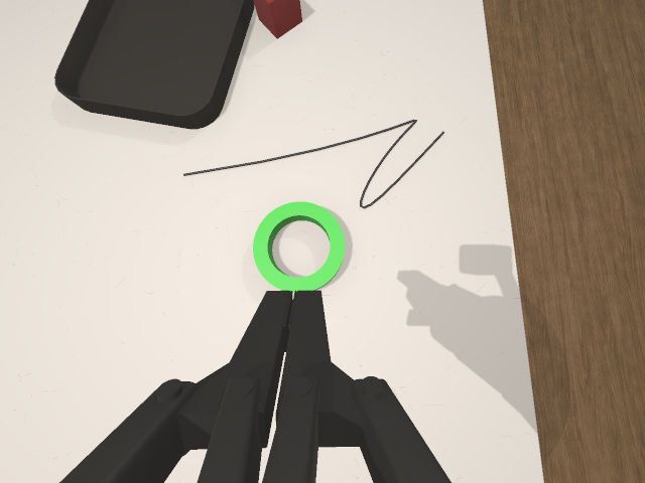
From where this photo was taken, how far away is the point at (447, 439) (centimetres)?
28.2 centimeters

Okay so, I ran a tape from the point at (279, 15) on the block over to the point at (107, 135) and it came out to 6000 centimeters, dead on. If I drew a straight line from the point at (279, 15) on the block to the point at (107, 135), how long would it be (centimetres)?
That 6000 centimeters doesn't fit this picture. I'd estimate 30.7 centimeters.

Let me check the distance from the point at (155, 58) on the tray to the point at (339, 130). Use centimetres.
31.1 centimeters

